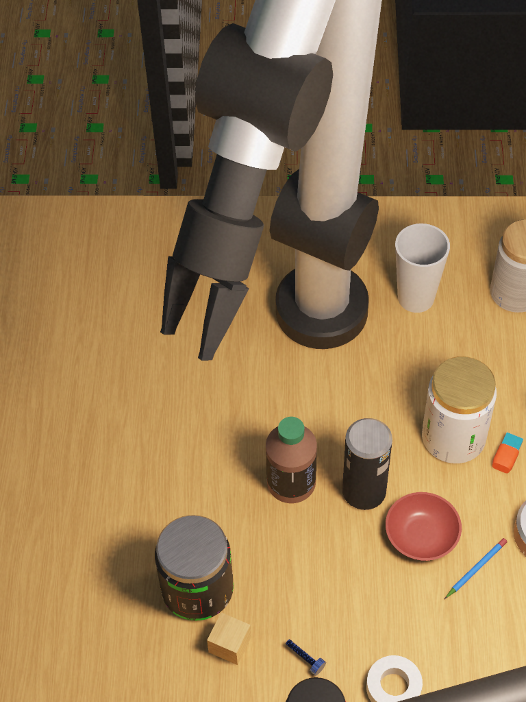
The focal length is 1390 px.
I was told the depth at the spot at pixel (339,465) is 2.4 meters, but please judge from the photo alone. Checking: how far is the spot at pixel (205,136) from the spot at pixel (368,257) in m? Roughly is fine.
1.5
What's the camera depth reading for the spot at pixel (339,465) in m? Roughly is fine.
1.7
